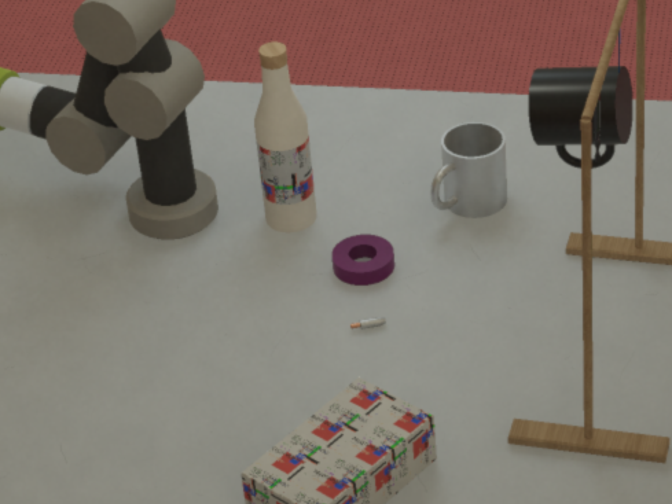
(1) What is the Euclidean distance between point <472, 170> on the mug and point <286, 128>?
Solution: 0.7 feet.
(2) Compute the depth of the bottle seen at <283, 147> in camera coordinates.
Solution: 8.1 feet.
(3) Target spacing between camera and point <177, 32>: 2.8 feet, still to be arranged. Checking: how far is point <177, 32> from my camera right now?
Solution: 14 feet.
